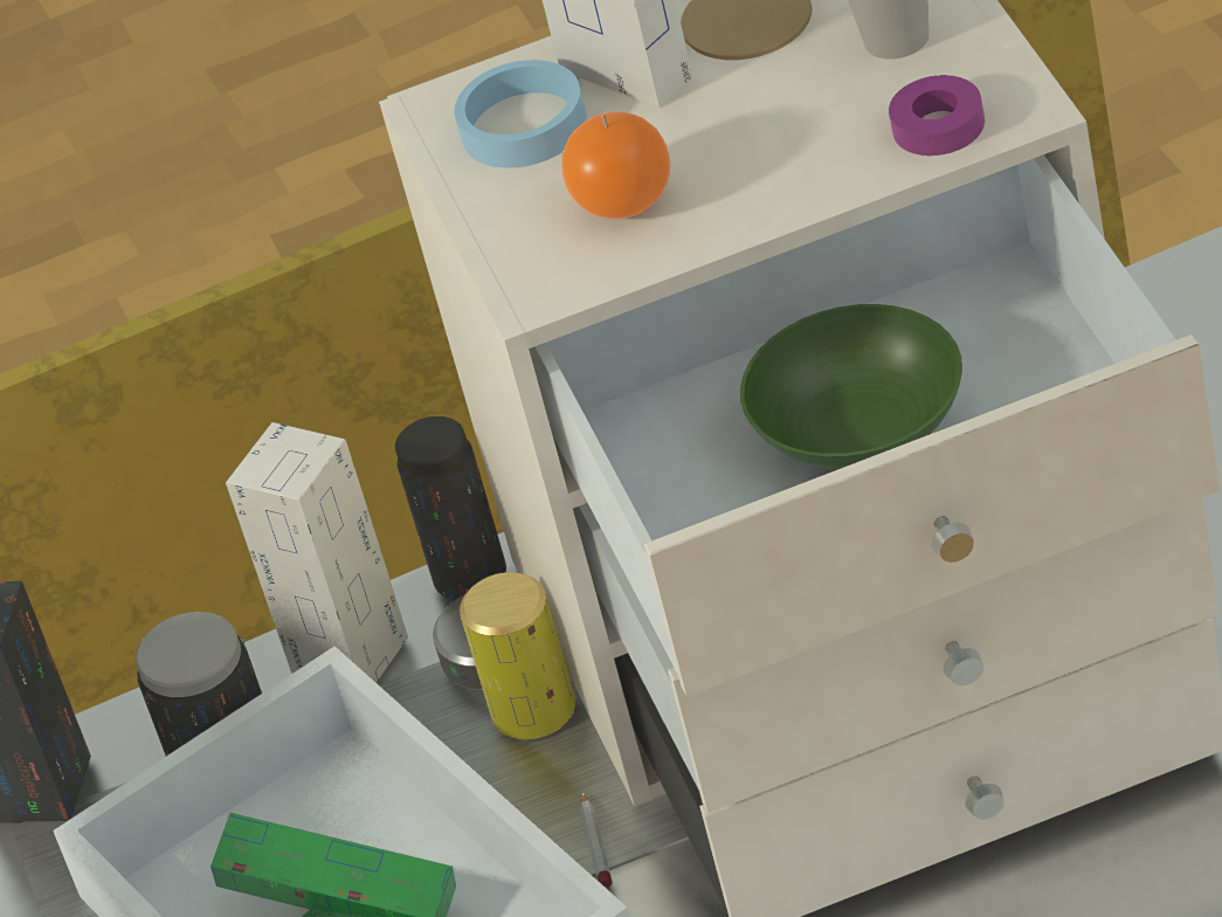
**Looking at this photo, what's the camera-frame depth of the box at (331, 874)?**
10.8 feet.

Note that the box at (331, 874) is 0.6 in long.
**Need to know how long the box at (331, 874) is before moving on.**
I think there's been a mix-up: it looks like 0.6 feet, not 0.6 in.

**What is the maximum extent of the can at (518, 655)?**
0.4 feet.

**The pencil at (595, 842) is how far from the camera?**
11 feet.

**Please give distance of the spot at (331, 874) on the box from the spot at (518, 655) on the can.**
0.7 feet.

